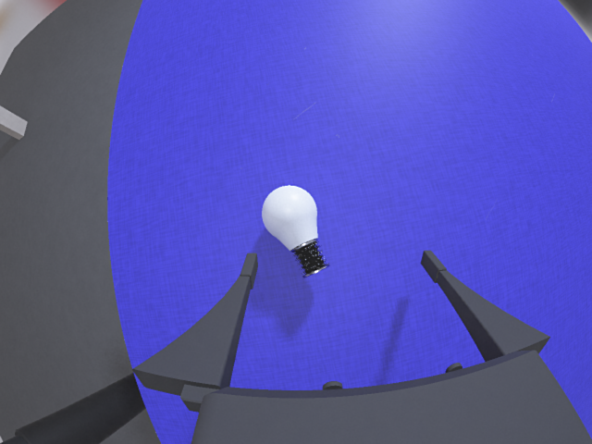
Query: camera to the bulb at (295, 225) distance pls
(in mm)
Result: The bulb at (295, 225) is at a depth of 133 millimetres.
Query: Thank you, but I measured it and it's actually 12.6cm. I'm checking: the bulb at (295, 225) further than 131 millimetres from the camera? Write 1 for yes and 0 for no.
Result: 0
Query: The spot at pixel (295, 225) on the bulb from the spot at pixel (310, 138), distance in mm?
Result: Going straight from the spot at pixel (295, 225) on the bulb to the spot at pixel (310, 138) covers 67 millimetres.
